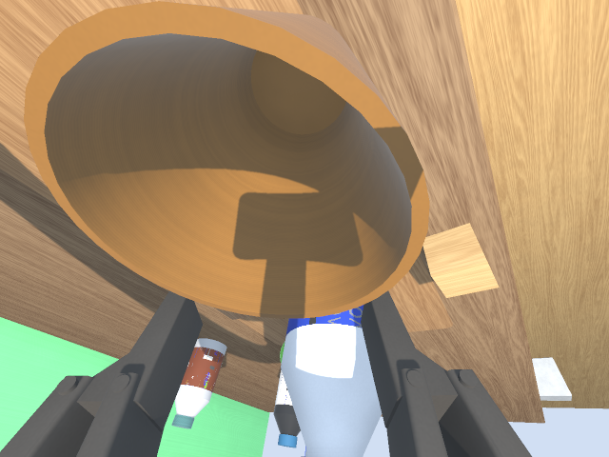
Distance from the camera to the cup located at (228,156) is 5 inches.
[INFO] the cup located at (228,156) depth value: 5 inches.
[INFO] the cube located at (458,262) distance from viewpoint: 8 inches.
